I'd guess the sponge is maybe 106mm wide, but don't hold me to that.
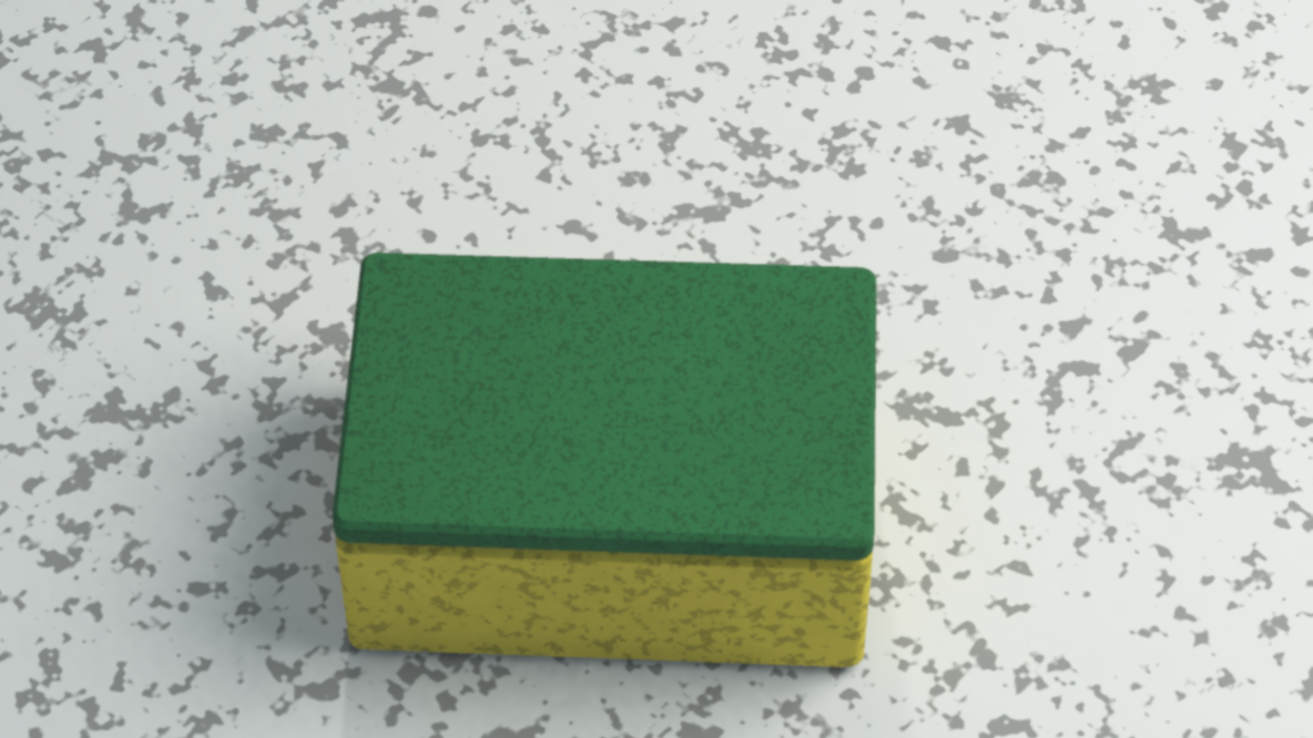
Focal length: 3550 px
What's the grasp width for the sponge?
Roughly 88mm.
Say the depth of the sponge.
Roughly 581mm.
